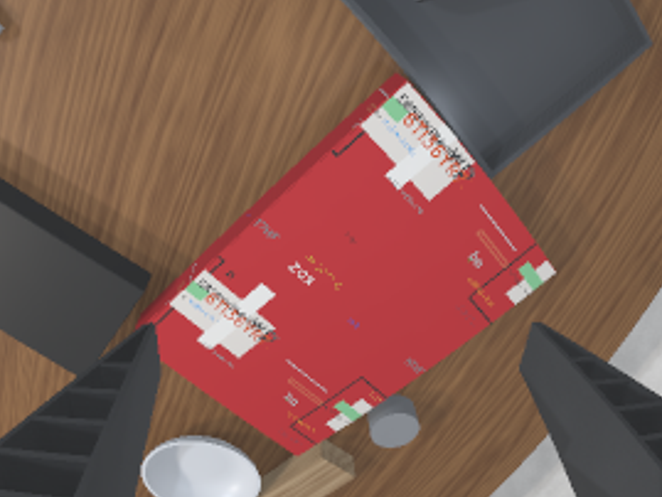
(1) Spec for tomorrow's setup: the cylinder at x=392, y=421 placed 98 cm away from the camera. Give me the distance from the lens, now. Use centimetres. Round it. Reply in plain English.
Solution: Its depth is about 40 cm.
